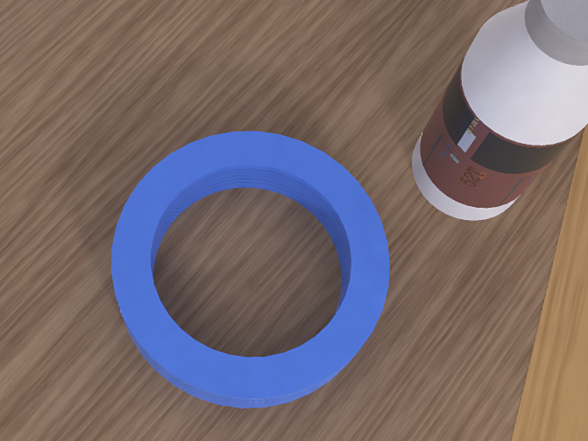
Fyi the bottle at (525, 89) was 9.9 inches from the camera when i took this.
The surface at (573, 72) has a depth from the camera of 9.6 inches.
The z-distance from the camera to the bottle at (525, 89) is 9.9 inches.
